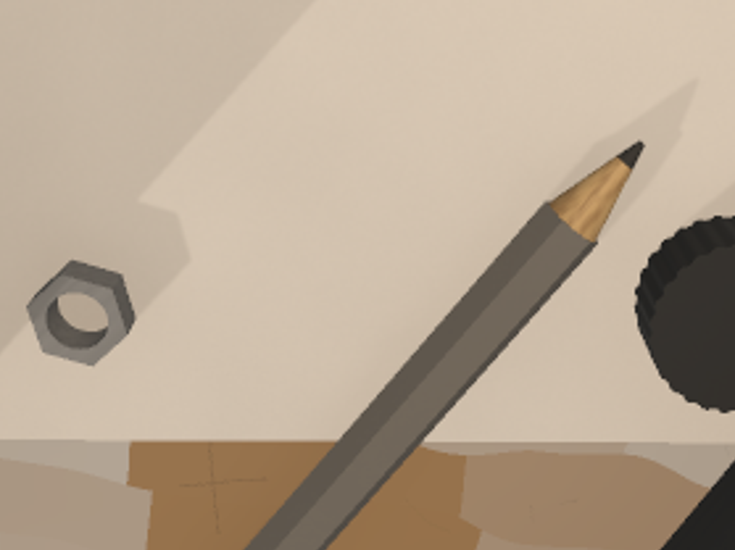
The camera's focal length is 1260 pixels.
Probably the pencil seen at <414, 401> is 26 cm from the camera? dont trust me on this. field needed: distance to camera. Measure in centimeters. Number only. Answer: 18.7
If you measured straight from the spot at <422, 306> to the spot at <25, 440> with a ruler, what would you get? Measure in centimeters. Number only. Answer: 6.6
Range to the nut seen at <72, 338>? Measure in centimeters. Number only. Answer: 19.1
